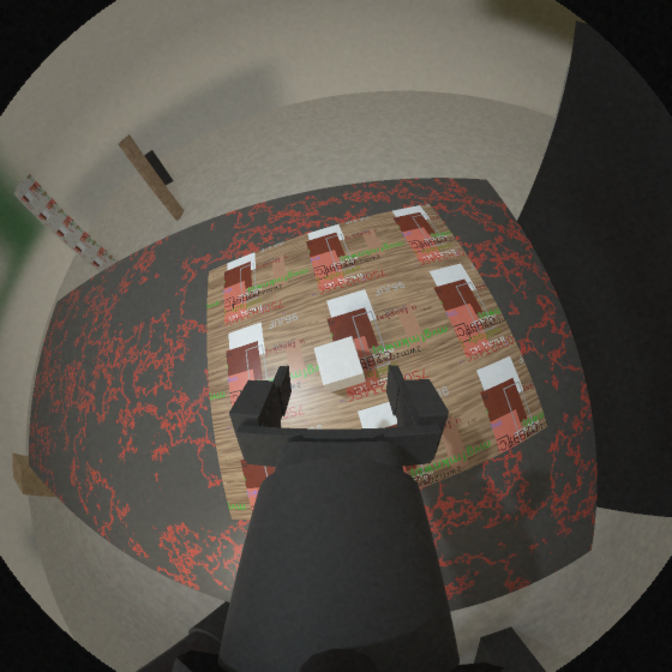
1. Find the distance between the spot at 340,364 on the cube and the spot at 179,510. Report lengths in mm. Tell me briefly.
327 mm or so.
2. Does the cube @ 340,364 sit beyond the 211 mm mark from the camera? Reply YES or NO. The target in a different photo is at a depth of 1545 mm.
YES
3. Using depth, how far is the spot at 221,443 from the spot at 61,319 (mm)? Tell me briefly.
About 936 mm, straight-line.
